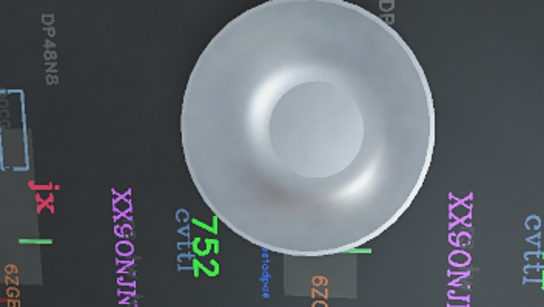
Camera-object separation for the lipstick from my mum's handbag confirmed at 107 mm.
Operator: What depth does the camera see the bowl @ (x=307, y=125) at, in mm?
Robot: Around 352 mm.
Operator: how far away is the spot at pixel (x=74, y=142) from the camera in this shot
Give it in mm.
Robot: Around 409 mm.
